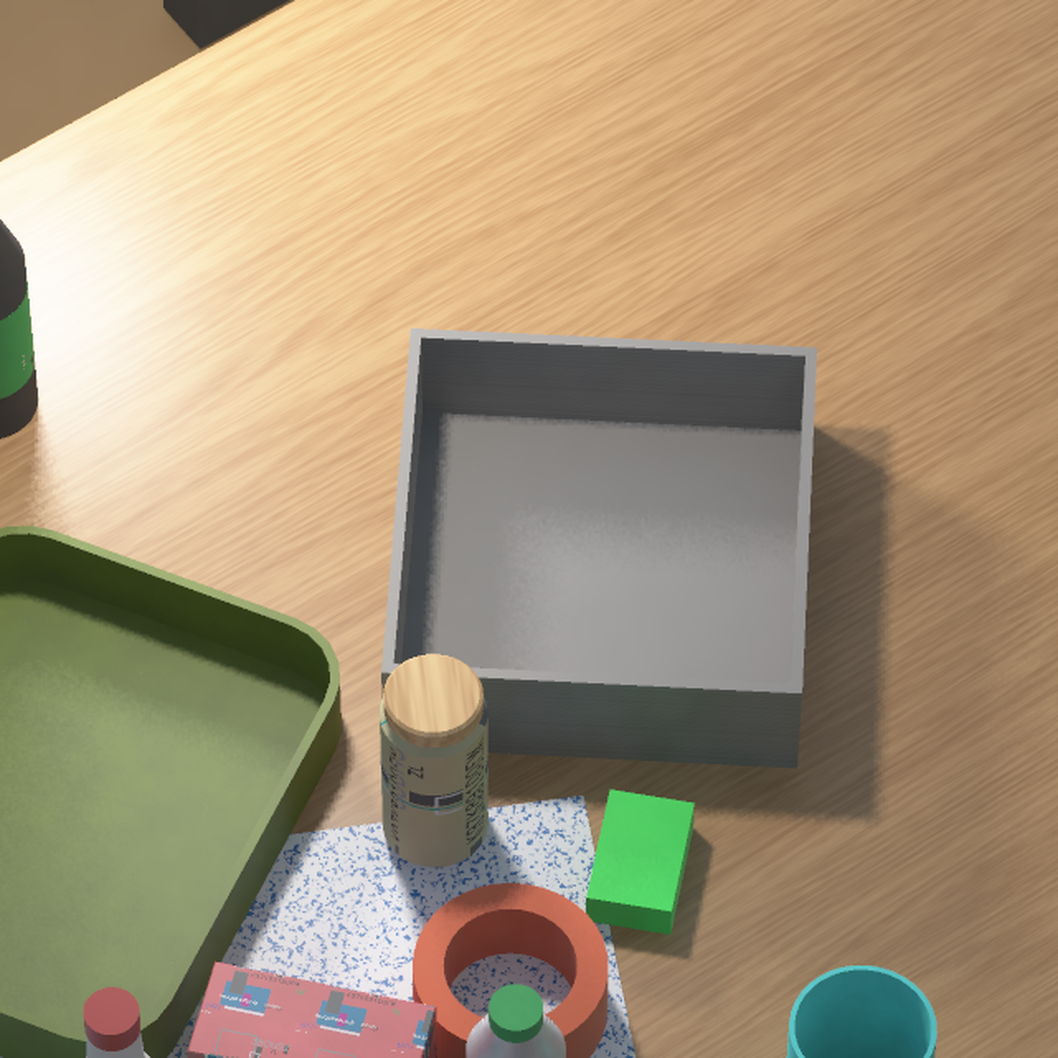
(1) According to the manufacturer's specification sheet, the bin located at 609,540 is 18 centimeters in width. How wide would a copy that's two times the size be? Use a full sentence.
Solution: That comes to 36 centimeters.
